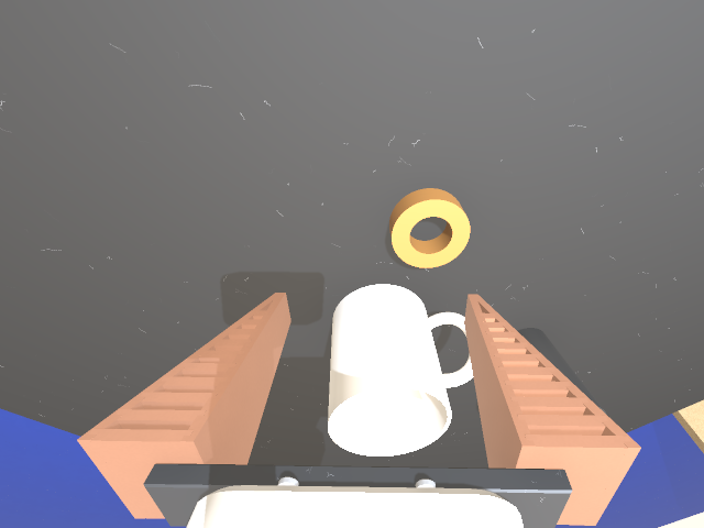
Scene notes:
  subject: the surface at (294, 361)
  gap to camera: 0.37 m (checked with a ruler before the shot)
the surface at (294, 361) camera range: 0.37 m
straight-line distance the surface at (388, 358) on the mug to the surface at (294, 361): 0.148 m
